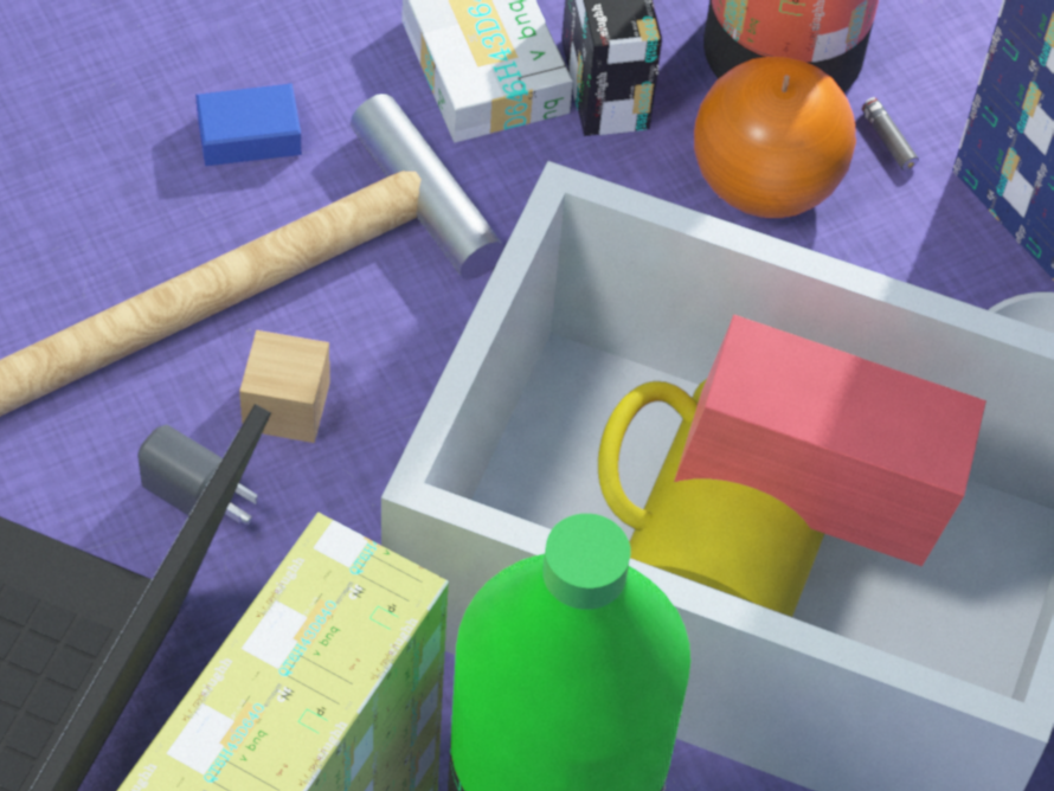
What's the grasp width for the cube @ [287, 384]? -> 41 mm
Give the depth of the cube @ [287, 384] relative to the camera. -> 1307 mm
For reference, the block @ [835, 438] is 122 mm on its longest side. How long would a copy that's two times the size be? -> 244 mm
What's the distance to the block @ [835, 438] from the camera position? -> 1185 mm
